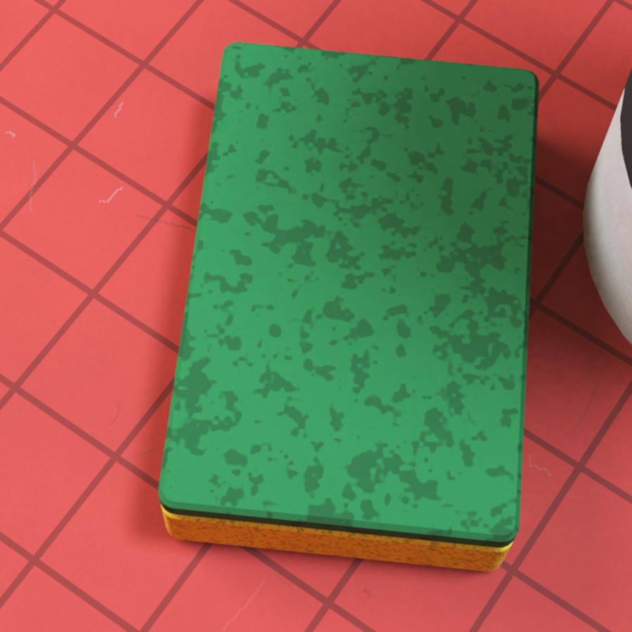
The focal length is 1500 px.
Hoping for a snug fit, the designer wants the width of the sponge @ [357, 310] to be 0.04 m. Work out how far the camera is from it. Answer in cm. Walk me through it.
True span ~ 6.7 cm
Endpoints: (188, 287), (528, 322)
Span in pixels = sqrt((528 - 188)**2 + (322 - 287)**2) = 342 px
Distance from the camera = focal length * true span / span in pixels = 1500 * 6.7 / 342 = 29.4 cm
